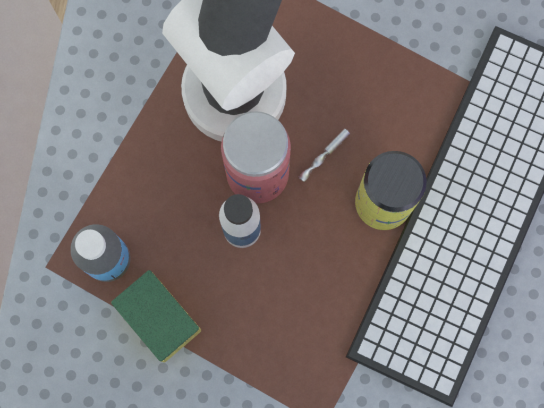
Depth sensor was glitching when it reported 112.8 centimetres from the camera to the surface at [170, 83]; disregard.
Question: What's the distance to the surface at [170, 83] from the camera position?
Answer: It's 119.4 centimetres away.

